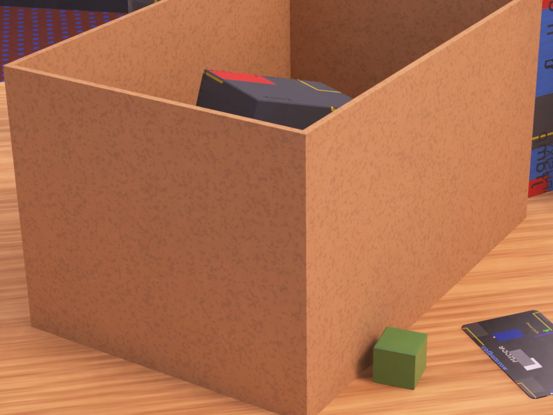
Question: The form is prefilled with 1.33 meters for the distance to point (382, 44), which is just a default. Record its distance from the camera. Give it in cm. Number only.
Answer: 95.1

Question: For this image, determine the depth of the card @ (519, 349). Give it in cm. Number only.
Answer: 78.2

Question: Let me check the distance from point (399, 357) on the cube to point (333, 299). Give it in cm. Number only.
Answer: 5.9

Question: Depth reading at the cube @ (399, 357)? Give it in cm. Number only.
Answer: 73.9

